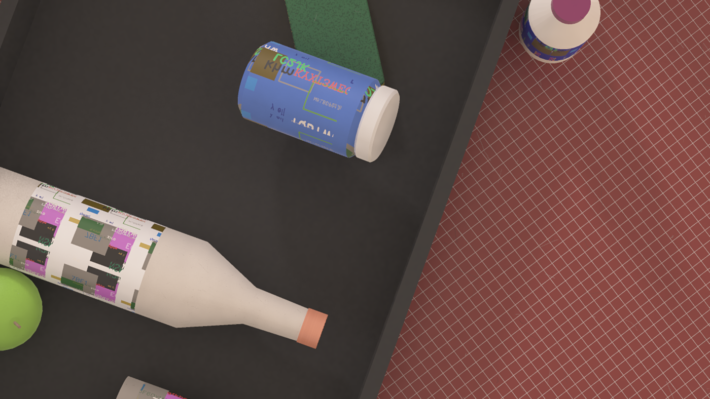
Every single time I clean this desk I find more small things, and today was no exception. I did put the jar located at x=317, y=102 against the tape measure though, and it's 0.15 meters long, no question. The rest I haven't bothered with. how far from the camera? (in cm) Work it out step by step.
Physical size ≈ 15.0 cm, as given
Endpoints: (243, 73), (391, 129)
Size in the image = √((391 - 243)² + (129 - 73)²) = 158 px
Focal length ≈ 1670 px
Depth = focal length · physical size / size in the image = 1670 · 15.0 / 158 = 158.5 cm
